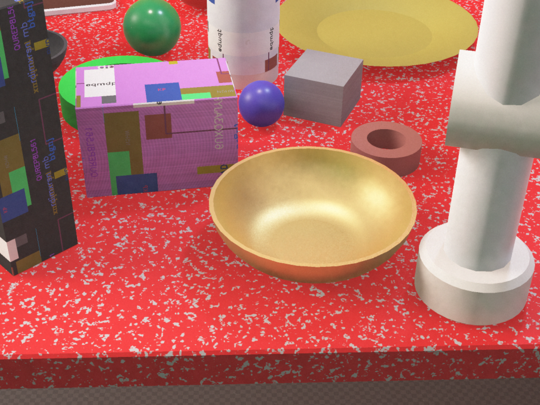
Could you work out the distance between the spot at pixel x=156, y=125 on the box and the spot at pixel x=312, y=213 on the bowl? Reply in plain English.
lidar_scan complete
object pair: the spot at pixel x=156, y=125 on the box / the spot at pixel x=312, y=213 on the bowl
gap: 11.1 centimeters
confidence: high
I get 11.1 centimeters.
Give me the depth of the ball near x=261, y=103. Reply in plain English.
It's 60.8 centimeters away.
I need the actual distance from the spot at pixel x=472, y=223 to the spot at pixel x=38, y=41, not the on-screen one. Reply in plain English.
23.8 centimeters
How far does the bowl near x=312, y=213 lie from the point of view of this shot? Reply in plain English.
Depth: 53.8 centimeters.
